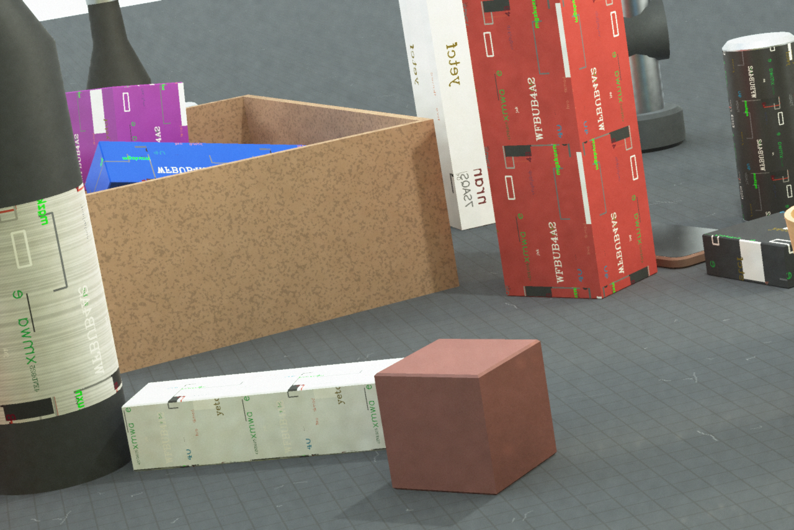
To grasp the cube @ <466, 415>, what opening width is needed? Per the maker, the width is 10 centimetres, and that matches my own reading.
10 centimetres
